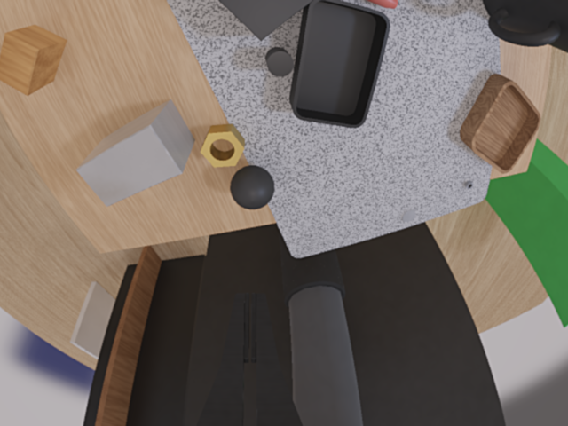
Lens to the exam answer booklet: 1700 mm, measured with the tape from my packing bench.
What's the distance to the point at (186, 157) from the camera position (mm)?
Roughly 200 mm.
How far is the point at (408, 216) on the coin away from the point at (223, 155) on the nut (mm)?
About 223 mm, straight-line.
